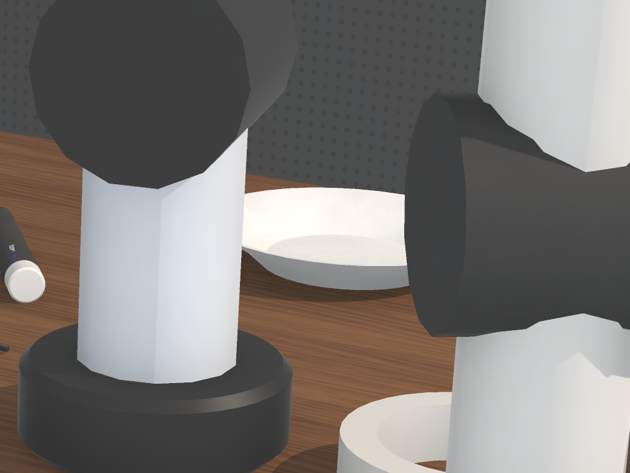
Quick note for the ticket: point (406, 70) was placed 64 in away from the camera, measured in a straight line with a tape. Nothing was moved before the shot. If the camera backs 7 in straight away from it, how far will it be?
71 in
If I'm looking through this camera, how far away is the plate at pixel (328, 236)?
48.6 in
